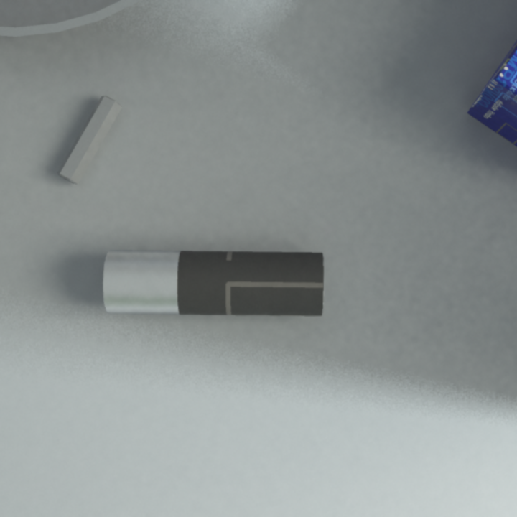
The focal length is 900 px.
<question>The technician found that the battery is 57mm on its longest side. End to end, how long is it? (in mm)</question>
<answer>57mm</answer>
